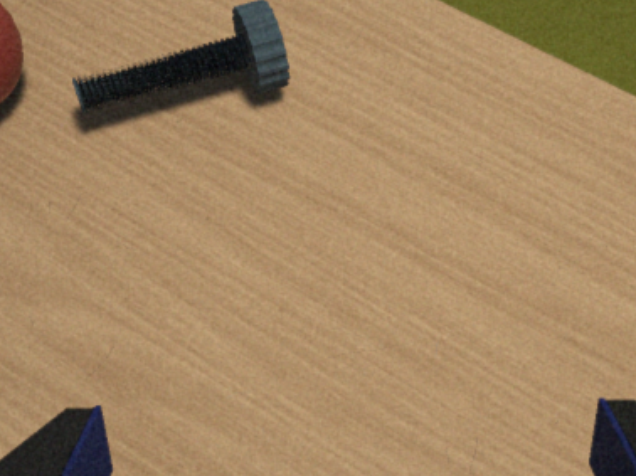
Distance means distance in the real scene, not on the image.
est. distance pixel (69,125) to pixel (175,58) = 0.057 m
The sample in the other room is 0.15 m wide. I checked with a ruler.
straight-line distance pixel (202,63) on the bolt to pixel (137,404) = 0.142 m
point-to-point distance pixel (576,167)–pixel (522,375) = 0.1 m
